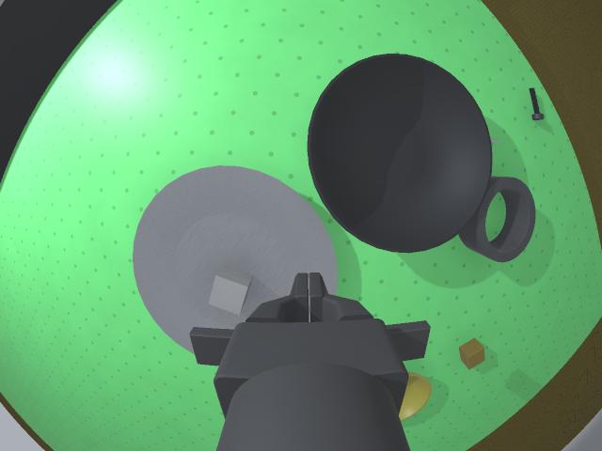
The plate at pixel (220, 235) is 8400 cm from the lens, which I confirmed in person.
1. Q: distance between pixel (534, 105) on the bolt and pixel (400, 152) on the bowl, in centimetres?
roughly 23.7 cm
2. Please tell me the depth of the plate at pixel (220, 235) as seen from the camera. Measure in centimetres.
That 8400 cm doesn't fit this picture. I'd estimate 29.8 cm.
